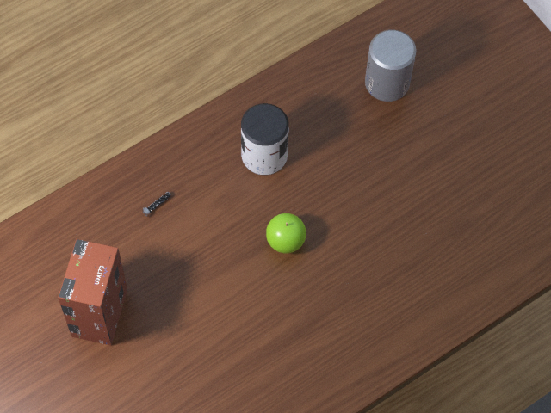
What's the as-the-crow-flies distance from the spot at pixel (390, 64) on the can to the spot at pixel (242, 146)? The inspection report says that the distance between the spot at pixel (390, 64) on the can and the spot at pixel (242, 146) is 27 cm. 27 cm
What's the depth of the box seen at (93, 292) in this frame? approx. 204 cm
